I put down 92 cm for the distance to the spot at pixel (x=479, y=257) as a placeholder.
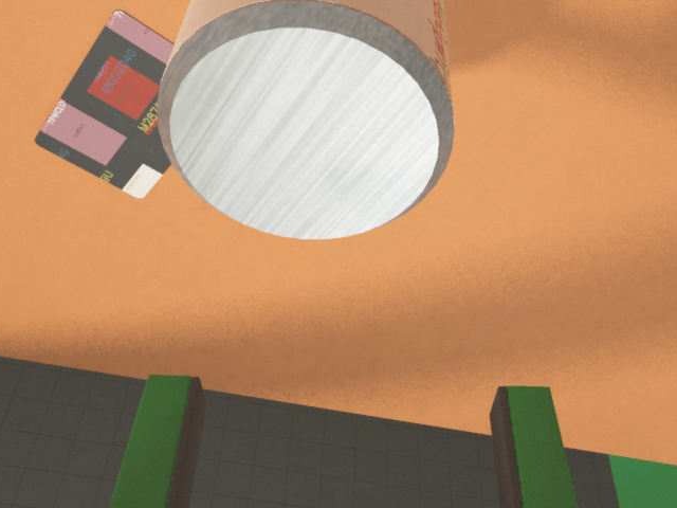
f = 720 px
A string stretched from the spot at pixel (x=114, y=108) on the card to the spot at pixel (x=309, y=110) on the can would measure 17 cm.
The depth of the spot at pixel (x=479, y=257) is 37 cm.
